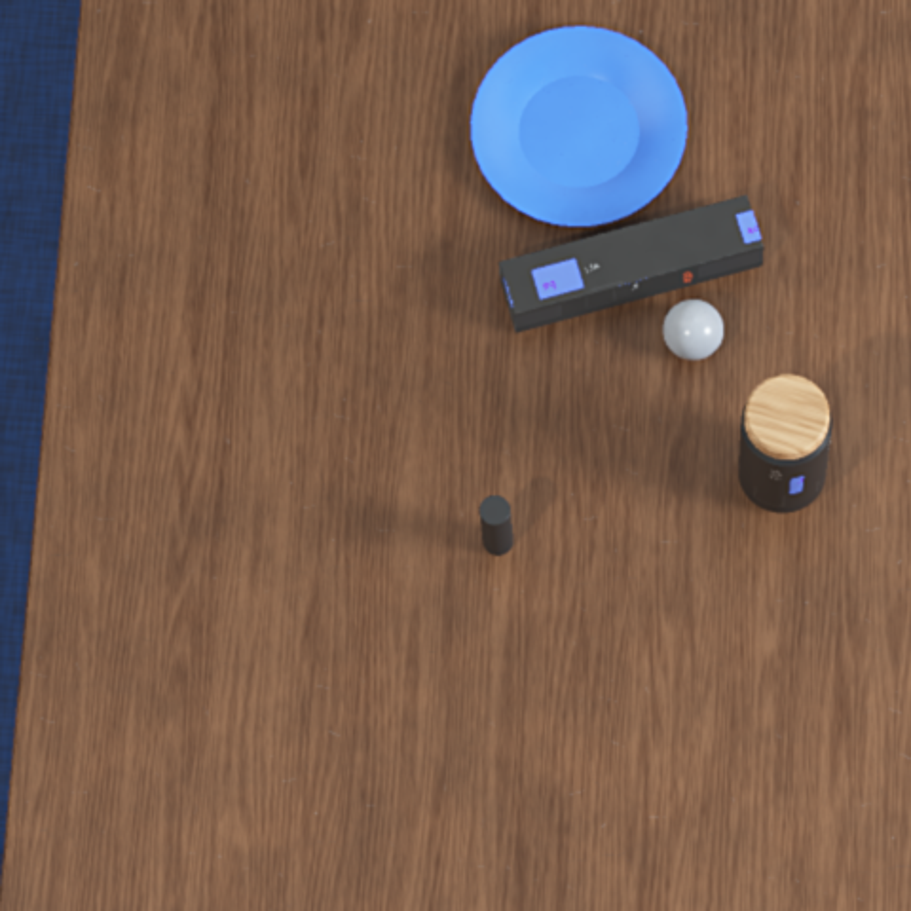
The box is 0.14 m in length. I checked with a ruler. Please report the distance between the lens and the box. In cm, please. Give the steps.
True size = 14.0 cm (from the question)
Opposite edges: (505, 298), (755, 229)
Size in the image = sqrt((755 - 505)^2 + (298 - 229)^2) = 259 px
Focal length: about 4440 px
Depth = focal length * true size / size in the image = 4440 * 14.0 / 259 = 240.0 cm
